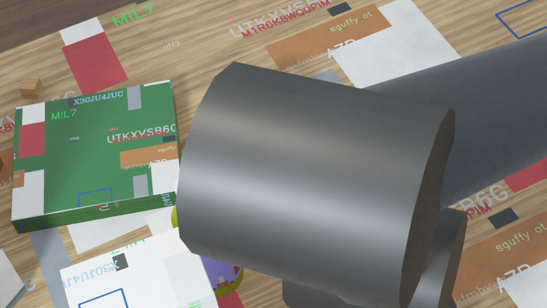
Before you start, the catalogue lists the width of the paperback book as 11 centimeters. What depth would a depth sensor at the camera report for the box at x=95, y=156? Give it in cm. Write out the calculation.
Real span ≈ 17.7 cm
Opposite edges: (12, 171), (179, 141)
Span in the image = √((179 − 12)² + (171 − 141)²) = 170 px
Focal length ≈ 900 px
Depth = focal length × real span / span in the image = 900 × 17.7 / 170 = 93.7 cm
